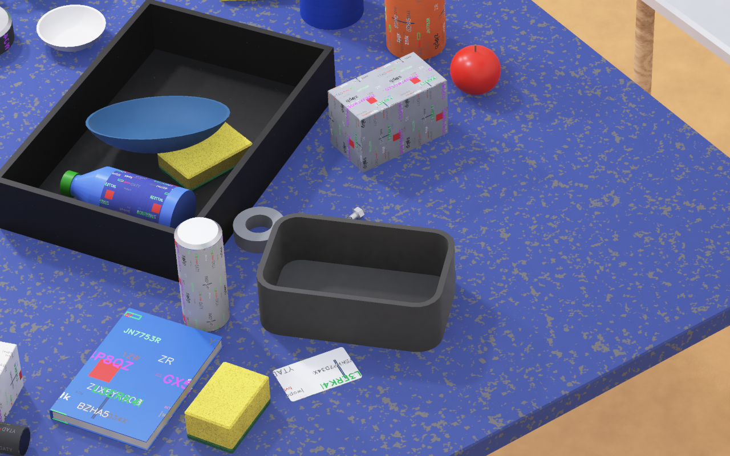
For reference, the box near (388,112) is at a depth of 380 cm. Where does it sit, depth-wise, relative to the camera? 380 cm, as you mentioned.
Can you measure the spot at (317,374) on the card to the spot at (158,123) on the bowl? I get 55 cm.
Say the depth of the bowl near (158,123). The camera is 390 cm from the bowl near (158,123).
